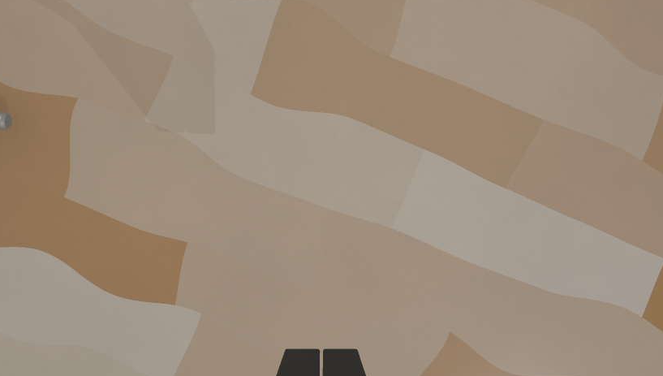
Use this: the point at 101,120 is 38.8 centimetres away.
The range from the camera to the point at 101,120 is 38.8 centimetres.
